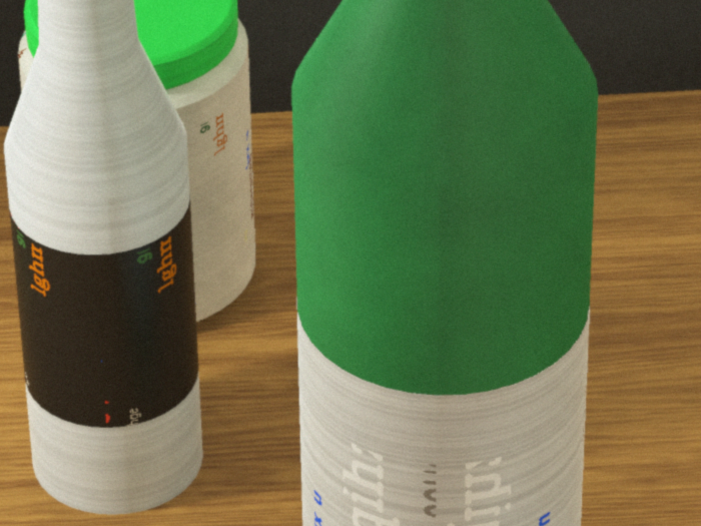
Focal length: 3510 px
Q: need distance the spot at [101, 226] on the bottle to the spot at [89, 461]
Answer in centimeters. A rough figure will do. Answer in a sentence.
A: The Euclidean distance from the spot at [101, 226] on the bottle to the spot at [89, 461] measures 10 centimetres.
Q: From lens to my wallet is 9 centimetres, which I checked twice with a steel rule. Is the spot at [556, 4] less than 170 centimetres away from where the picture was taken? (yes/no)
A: Yes.
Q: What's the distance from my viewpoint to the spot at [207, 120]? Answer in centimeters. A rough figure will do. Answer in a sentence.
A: In camera coordinates, the spot at [207, 120] has a depth of 123 centimetres.
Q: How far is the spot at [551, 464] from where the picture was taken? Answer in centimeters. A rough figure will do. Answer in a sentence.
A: Along the camera's viewing axis, the spot at [551, 464] is 106 centimetres out.
